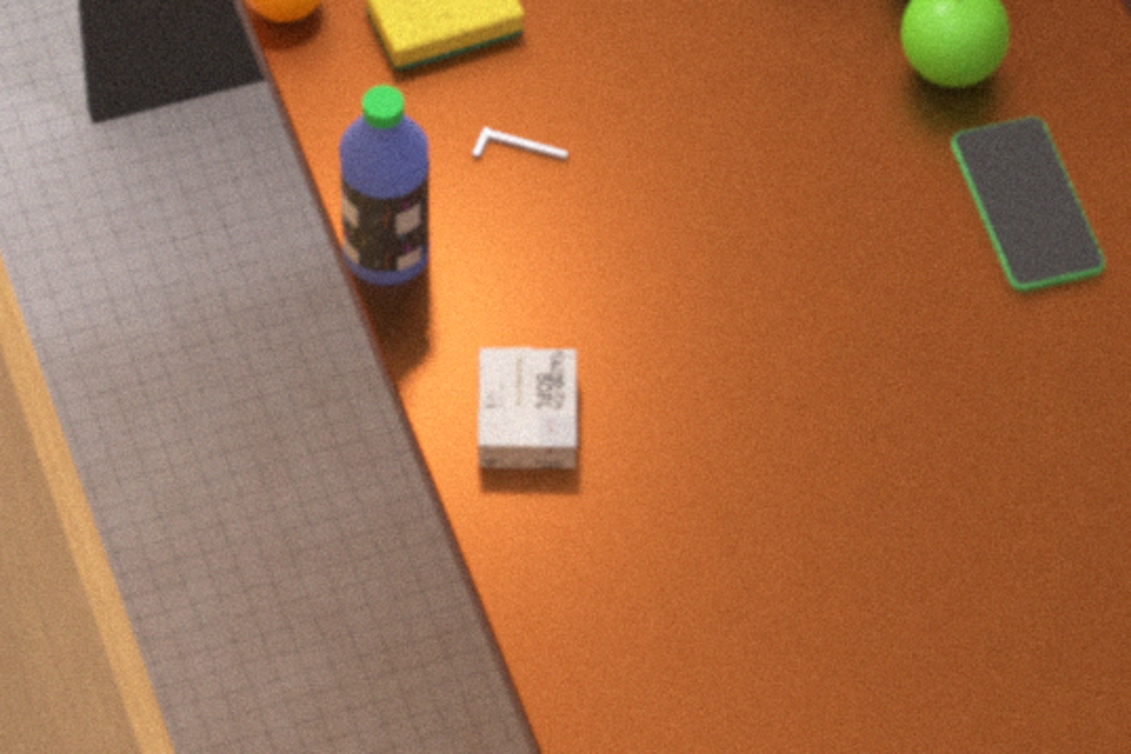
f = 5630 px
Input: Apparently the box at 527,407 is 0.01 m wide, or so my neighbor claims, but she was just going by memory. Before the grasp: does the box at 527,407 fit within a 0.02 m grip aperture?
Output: no
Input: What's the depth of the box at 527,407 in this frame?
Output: 4.08 m
